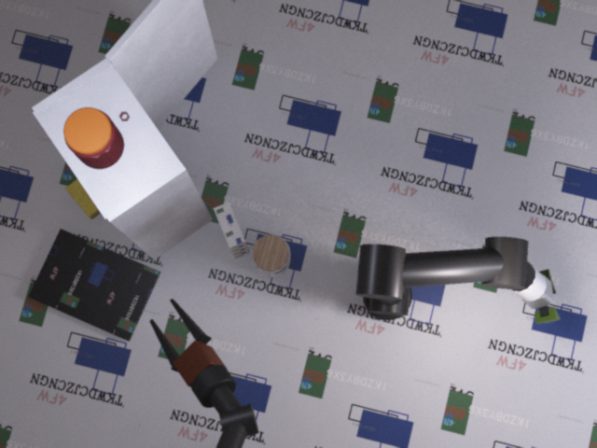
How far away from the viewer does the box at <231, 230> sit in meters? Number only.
2.15
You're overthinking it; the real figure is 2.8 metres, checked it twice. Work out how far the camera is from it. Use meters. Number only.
2.8
